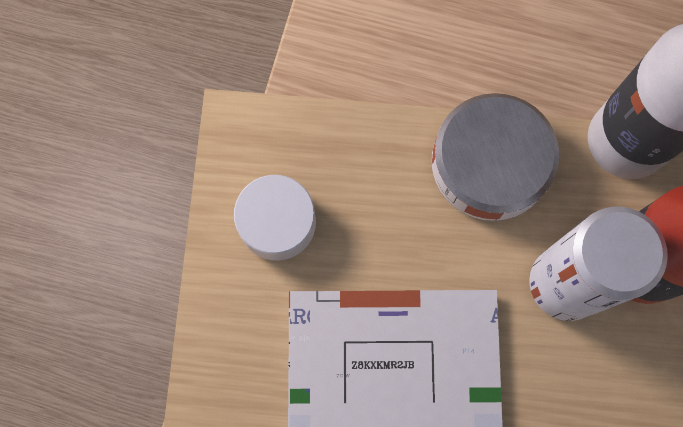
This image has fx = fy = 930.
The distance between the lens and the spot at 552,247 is 23.4 inches.
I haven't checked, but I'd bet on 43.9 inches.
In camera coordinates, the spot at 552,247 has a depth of 23.4 inches.
